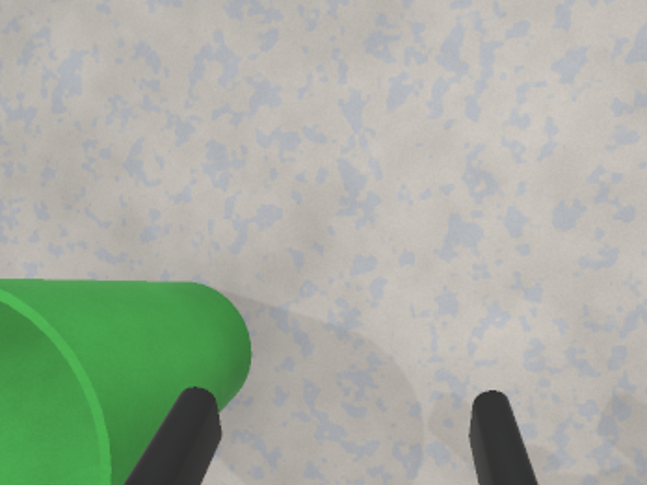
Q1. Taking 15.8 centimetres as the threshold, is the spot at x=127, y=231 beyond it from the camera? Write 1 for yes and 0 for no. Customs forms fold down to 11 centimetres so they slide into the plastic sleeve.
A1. 1

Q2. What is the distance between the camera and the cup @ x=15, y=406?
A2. about 18.5 centimetres

